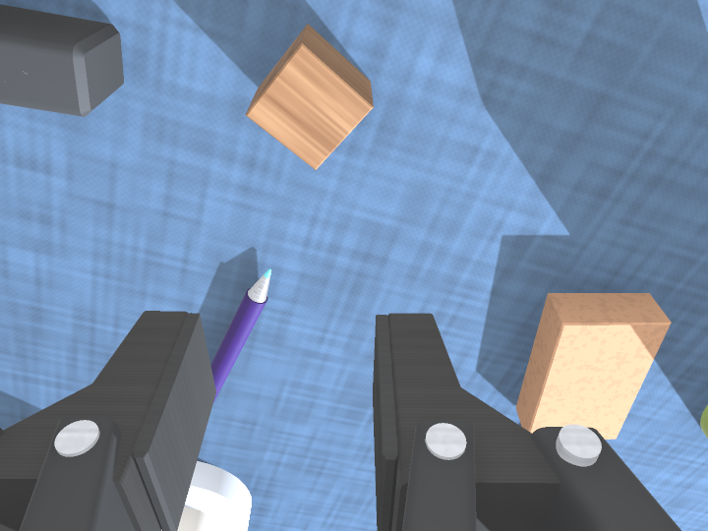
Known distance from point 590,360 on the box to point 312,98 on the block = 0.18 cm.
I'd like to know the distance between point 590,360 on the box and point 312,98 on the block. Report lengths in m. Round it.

0.18 cm can't be right. It looks like about 0.18 m.

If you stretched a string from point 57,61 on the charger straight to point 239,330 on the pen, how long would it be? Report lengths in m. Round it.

0.14 m

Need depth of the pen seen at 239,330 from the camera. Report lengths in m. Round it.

0.26 m

